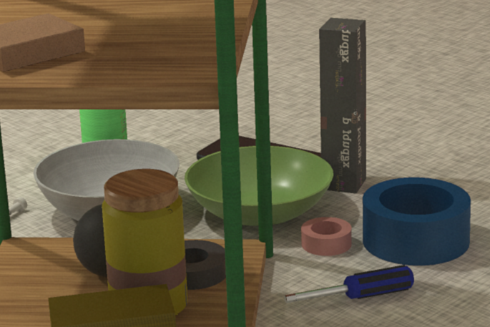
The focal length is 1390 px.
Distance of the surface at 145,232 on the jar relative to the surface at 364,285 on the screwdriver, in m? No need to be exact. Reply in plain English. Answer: ~0.2 m
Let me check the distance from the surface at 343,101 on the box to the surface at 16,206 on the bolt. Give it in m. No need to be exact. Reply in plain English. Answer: About 0.4 m, straight-line.
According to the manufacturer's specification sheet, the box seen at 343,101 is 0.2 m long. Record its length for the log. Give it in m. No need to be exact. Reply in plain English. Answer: It's 0.2 m long.
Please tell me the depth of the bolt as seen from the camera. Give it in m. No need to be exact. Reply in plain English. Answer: That's 1.6 m.
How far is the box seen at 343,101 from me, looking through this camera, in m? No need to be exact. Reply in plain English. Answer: The depth is 1.6 m.
